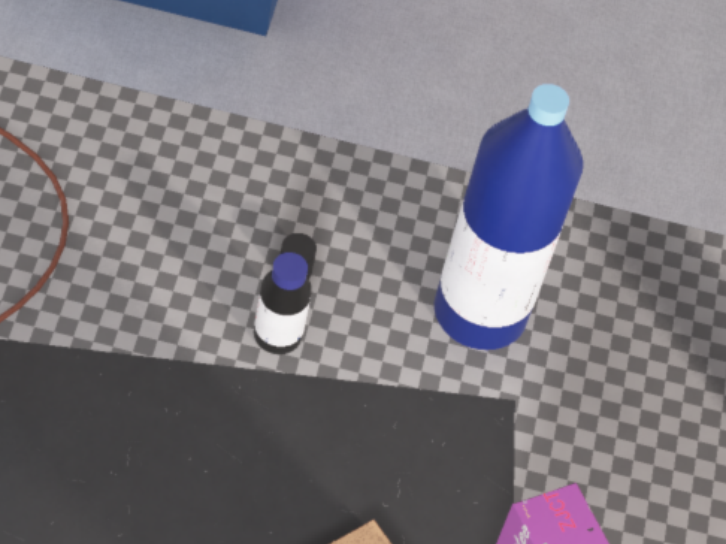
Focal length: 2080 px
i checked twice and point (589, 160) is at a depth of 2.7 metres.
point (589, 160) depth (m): 2.7
